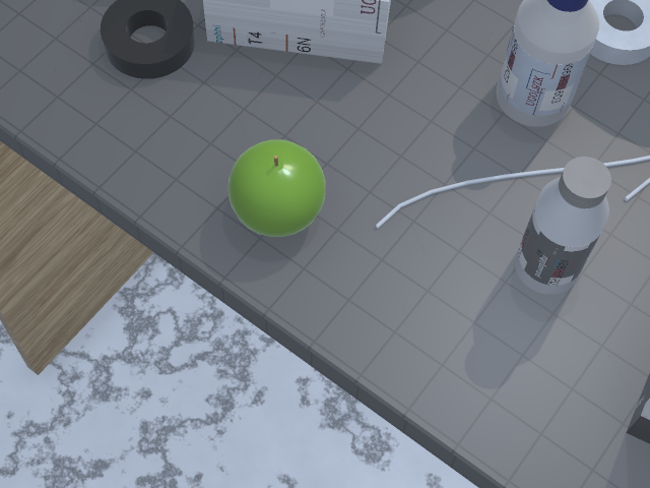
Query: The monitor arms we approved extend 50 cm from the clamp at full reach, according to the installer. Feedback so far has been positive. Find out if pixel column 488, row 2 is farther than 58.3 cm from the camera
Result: yes
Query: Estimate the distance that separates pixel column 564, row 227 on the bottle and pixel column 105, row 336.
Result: About 101.8 cm apart.
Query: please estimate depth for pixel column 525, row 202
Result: Looks like 81.5 cm.
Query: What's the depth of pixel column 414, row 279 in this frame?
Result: 78.4 cm or so.
